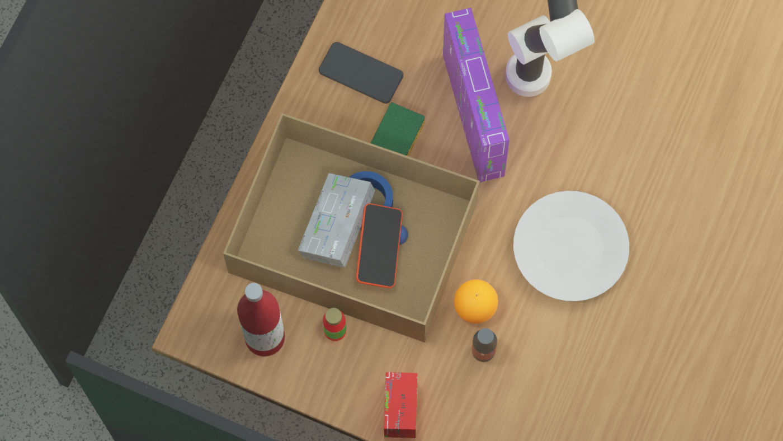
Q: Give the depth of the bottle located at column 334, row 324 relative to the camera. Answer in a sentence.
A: The camera sees the bottle located at column 334, row 324 at a depth of 374 centimeters.
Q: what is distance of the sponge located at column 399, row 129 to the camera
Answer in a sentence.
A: Measured from the camera, the sponge located at column 399, row 129 is 393 centimeters away.
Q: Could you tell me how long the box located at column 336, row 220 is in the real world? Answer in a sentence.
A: The longest visible dimension of the box located at column 336, row 220 is 17 centimeters.
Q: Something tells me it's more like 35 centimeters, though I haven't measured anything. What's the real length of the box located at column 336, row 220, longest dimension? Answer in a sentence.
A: The overall length of the box located at column 336, row 220 works out to 17 centimeters.
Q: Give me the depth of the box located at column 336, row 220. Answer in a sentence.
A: The box located at column 336, row 220 sits 380 centimeters from the camera.
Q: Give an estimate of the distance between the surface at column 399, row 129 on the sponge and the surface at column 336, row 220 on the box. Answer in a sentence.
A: The vector from the surface at column 399, row 129 on the sponge to the surface at column 336, row 220 on the box has a length of 25 centimeters.
